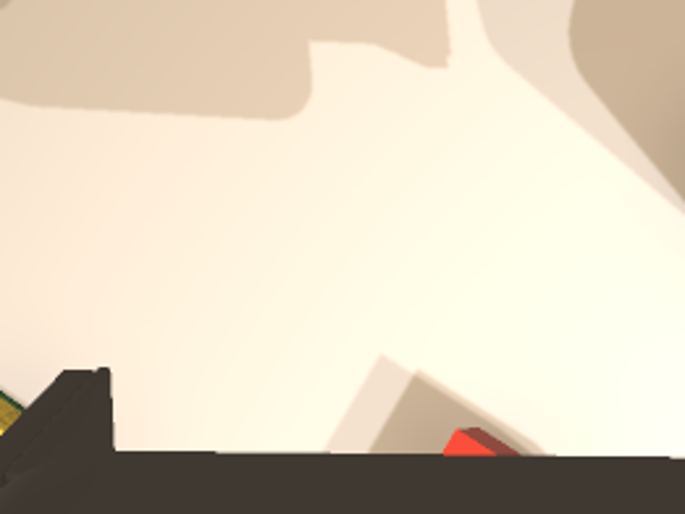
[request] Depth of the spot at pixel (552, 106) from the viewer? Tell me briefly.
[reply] 388mm from the camera.
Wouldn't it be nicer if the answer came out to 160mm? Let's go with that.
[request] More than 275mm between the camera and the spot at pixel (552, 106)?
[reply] yep
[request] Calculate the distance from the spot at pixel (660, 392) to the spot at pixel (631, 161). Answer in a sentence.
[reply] I get 82mm.
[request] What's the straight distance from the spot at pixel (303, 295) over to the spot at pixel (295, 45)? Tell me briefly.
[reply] Straight line: 99mm.
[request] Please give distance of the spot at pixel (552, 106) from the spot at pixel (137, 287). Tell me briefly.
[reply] About 173mm apart.
